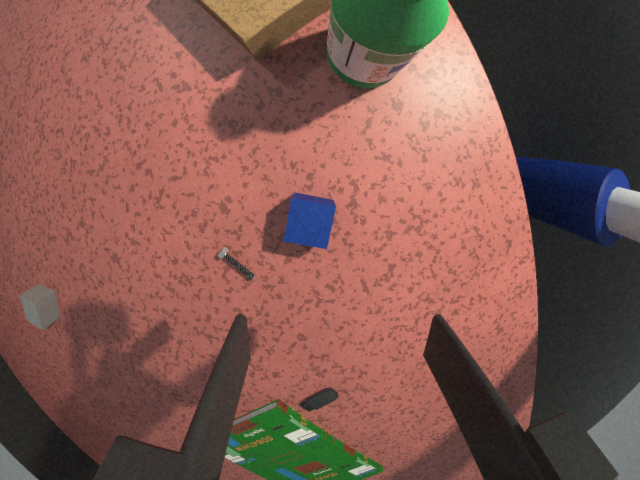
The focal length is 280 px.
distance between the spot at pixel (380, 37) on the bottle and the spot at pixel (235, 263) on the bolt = 7.1 inches
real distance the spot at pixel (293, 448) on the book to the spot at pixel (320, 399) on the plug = 4.1 inches
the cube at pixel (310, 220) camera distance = 7.1 inches
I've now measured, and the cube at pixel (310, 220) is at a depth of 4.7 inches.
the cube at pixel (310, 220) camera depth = 4.7 inches
